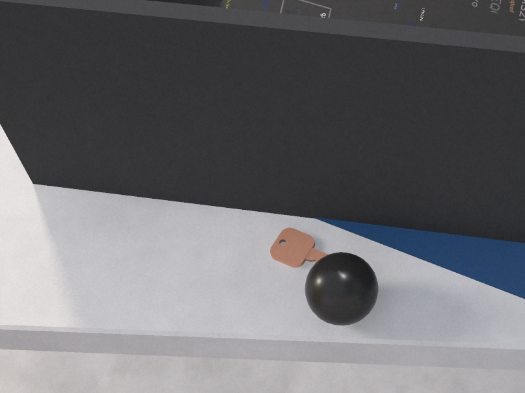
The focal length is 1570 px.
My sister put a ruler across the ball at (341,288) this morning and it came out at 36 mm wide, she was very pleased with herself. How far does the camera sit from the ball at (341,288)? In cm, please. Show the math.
Physical span ≈ 3.6 cm (as stated)
Edge pixels: (315, 262), (367, 314)
Span in pixels = √((367 − 315)² + (314 − 262)²) = 74 px
Distance = focal length × physical span ÷ span in pixels = 1570 × 3.6 ÷ 74 = 76.4 cm
